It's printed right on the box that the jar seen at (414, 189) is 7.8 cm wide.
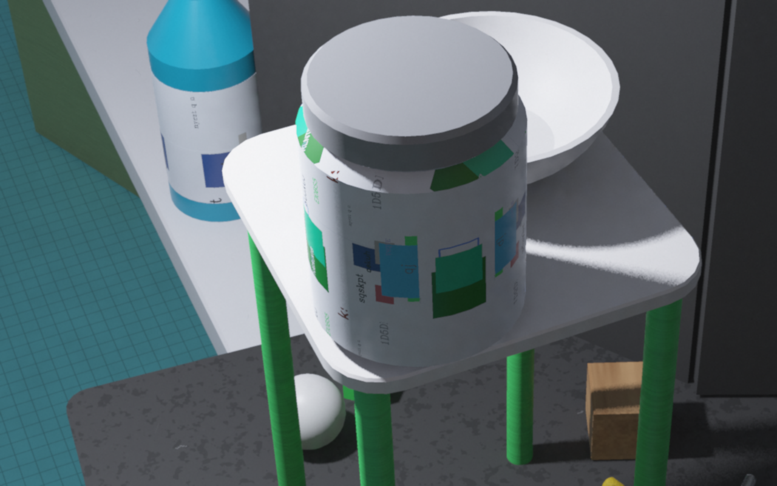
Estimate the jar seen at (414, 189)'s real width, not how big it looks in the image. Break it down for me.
Real span ~ 7.8 cm, as given
Answer: 7.8 cm
